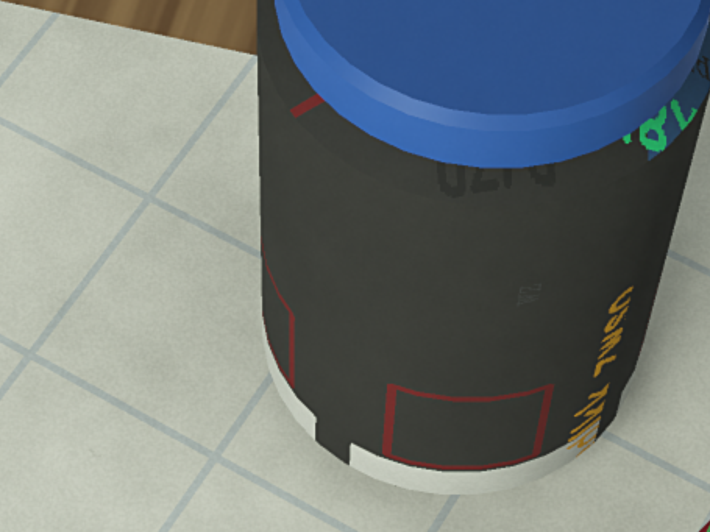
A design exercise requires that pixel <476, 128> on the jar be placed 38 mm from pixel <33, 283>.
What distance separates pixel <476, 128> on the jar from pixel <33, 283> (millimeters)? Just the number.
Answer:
174
